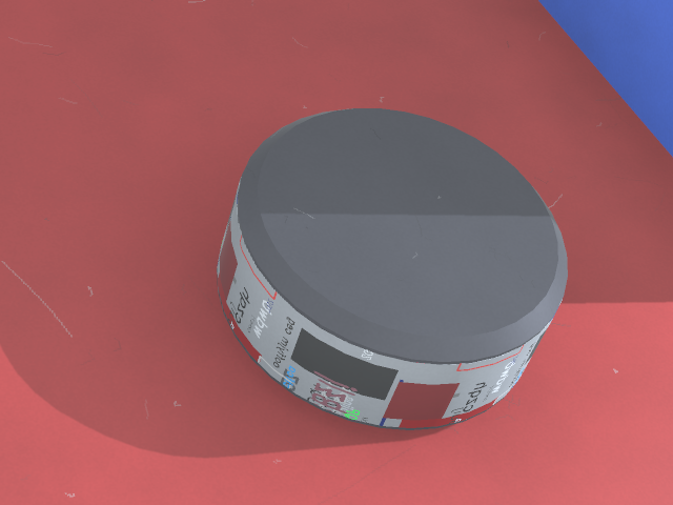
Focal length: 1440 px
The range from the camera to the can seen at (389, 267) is 341 millimetres.
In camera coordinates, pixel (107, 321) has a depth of 354 millimetres.
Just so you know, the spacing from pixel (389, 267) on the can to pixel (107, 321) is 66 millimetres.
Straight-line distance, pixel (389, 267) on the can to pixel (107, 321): 66 millimetres.
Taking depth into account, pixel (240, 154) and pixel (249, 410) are 83 millimetres apart.
